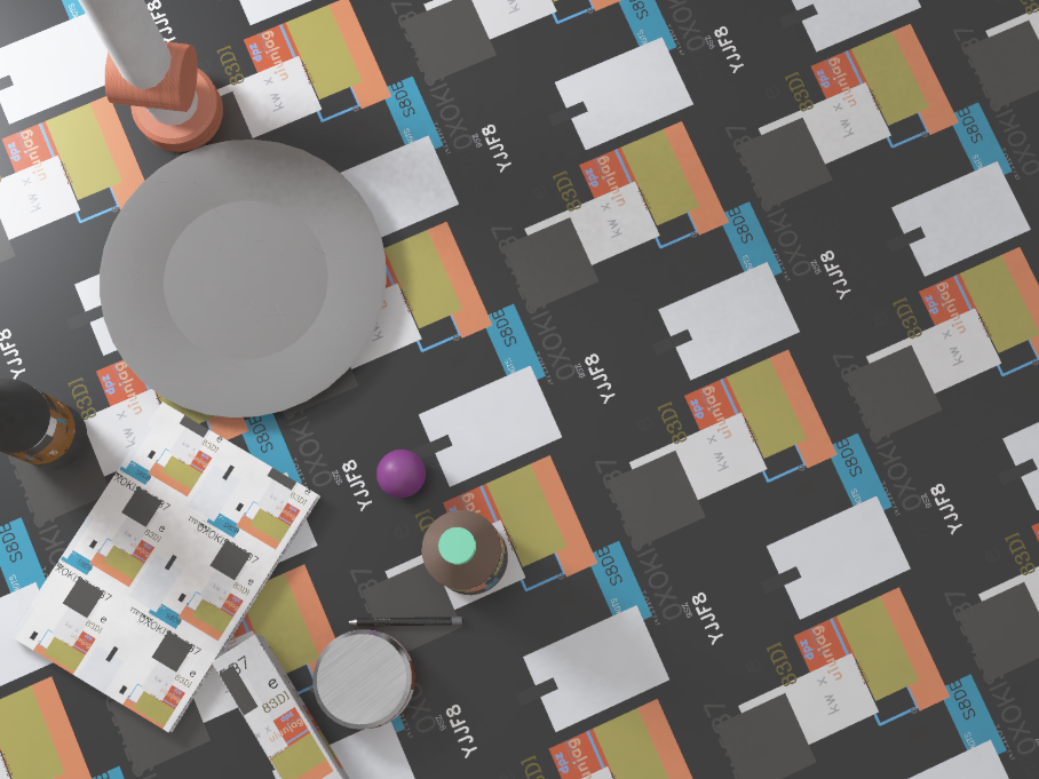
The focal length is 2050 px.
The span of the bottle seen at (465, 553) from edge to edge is 7 cm.
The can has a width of 9 cm.
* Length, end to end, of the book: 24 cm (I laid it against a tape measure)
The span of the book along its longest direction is 24 cm.
